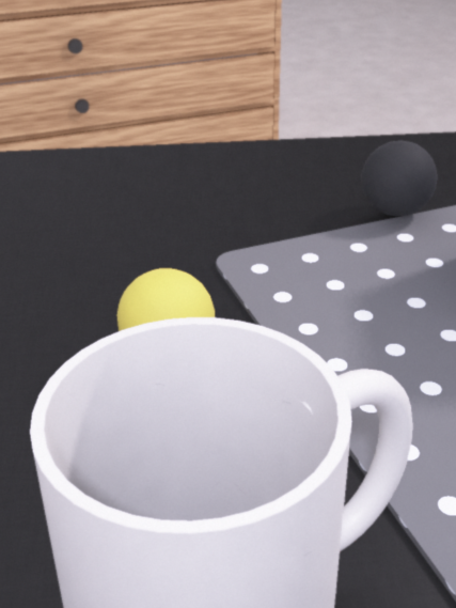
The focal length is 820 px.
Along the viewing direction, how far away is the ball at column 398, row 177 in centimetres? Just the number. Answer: 45
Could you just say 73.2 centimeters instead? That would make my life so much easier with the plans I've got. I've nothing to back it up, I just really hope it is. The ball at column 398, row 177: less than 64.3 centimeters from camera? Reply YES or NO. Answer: YES
